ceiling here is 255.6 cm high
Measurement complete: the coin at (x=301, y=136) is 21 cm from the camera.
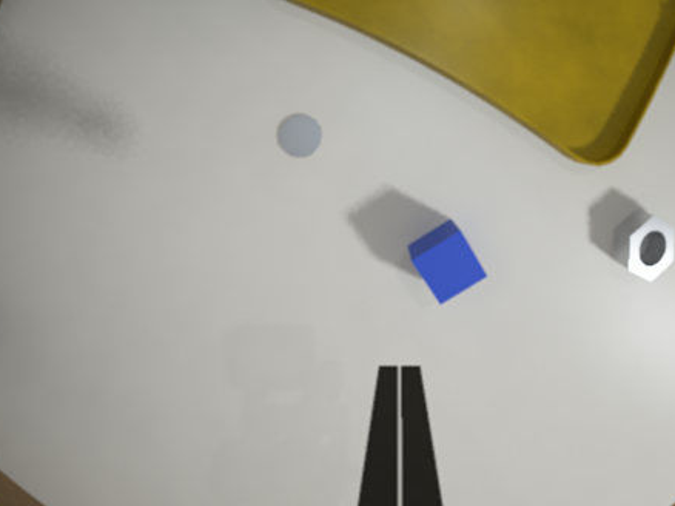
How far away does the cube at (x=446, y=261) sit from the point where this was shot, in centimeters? 19.3 centimeters from the camera.
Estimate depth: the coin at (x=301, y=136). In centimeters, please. It's 21 centimeters away.
